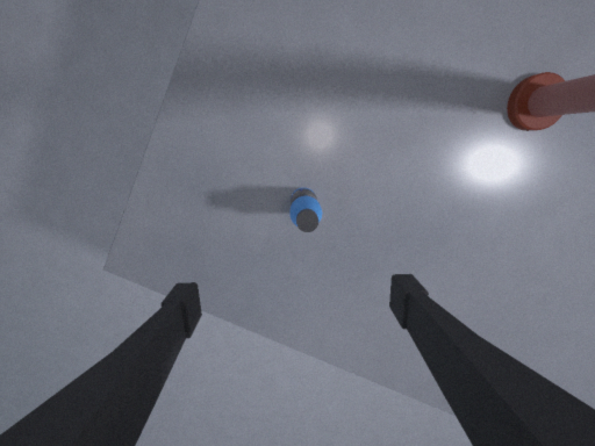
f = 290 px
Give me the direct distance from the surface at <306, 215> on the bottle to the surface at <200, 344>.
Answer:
51.9 inches
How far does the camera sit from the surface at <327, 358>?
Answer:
24.3 inches
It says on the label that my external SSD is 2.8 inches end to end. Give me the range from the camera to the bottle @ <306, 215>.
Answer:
14.8 inches
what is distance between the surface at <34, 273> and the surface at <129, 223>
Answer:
47.9 inches
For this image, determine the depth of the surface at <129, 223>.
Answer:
21 inches
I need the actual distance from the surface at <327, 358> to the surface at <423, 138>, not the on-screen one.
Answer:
19 inches
